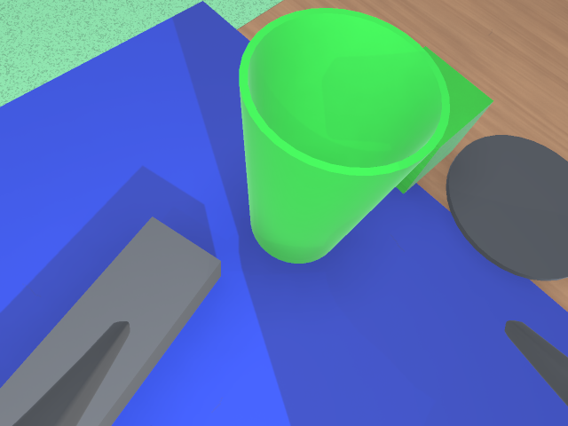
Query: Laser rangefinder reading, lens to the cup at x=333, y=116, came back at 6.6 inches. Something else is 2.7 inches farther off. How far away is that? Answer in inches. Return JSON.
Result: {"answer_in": 9.3}
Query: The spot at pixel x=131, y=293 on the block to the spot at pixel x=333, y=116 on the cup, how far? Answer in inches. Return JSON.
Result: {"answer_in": 3.9}
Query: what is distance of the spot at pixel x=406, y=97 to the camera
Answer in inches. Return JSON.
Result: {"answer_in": 5.5}
